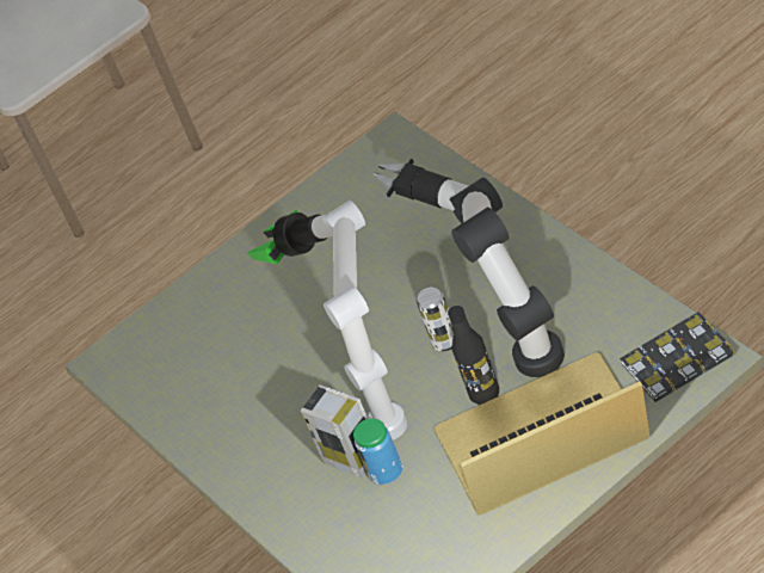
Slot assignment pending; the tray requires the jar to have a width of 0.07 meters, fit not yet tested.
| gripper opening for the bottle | 0.06 meters |
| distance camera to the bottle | 4.35 meters |
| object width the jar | 0.06 meters |
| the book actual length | 0.18 meters |
